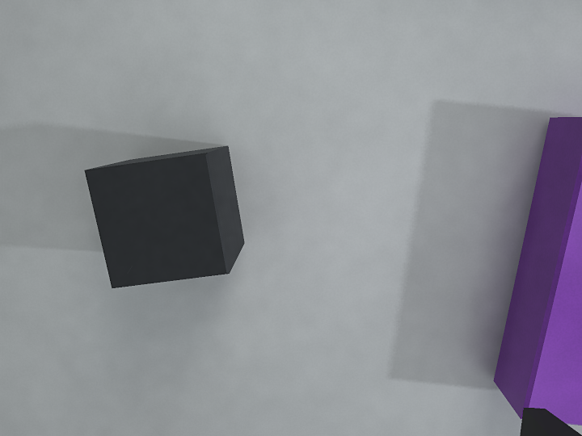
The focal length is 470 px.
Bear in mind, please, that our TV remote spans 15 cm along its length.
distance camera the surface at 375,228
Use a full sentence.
The z-distance from the camera to the surface at 375,228 is 20.4 cm.
